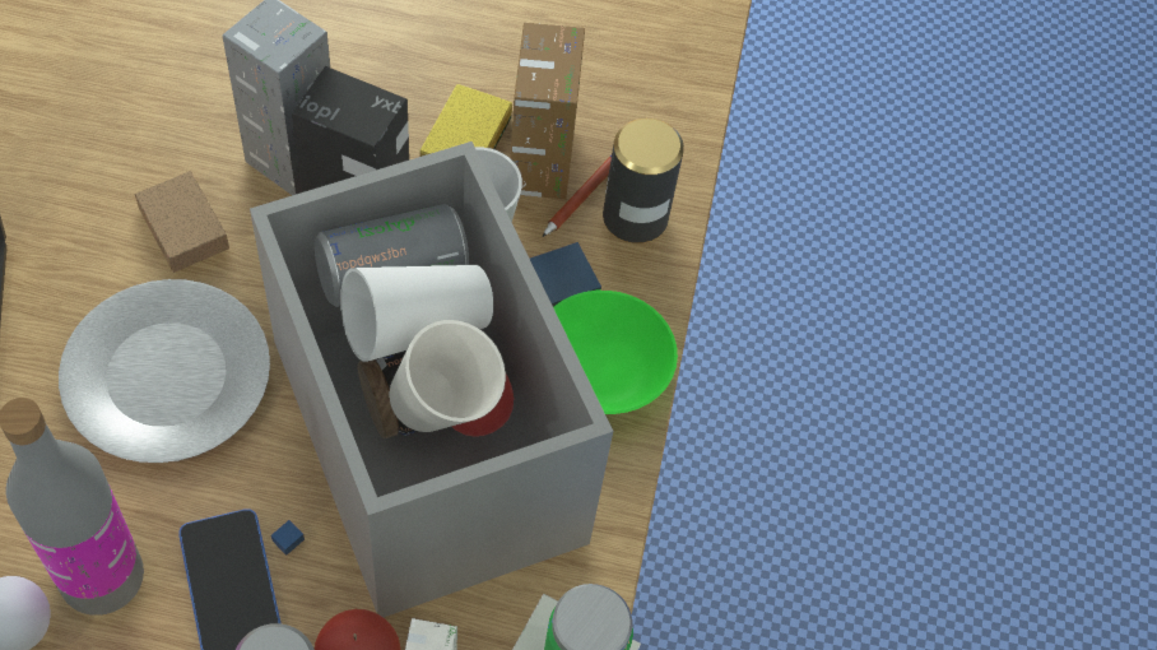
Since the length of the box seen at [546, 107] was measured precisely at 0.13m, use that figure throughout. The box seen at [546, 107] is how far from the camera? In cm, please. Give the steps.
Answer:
Physical size = 13.0 cm (given)
Endpoints: (535, 195), (553, 26)
Size in pixels = sqrt((553 - 535)**2 + (195 - 26)**2) = 170 px
Focal length ~ 1530 px
Depth = focal length * physical size / size in pixels = 1530 * 13.0 / 170 = 117.0 cm
